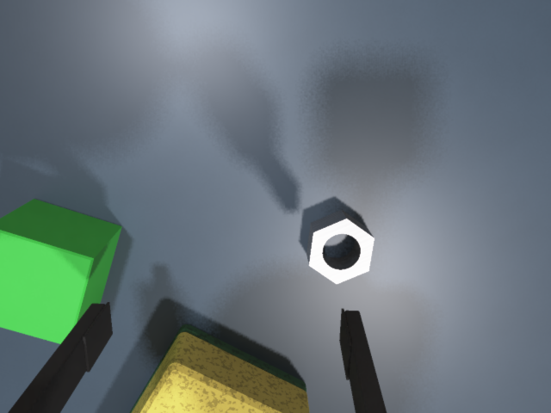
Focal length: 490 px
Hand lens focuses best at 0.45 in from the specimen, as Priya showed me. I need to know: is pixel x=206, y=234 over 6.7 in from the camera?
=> yes
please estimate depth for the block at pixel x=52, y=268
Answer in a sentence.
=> The camera is 7 in from the block at pixel x=52, y=268.
